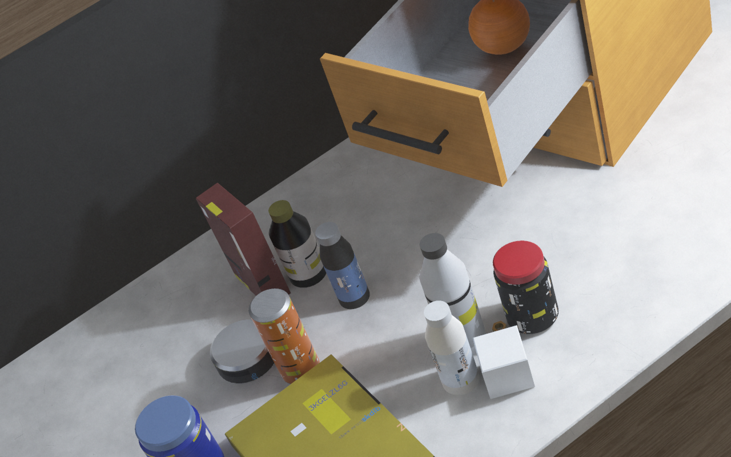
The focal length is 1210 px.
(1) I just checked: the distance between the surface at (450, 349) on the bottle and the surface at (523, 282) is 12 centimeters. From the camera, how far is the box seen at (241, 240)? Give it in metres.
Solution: 1.56
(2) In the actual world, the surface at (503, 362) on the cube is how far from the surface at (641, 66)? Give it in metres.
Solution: 0.49
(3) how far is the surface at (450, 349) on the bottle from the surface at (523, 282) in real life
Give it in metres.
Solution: 0.12
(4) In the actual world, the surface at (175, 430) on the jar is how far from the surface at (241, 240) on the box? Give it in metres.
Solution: 0.28
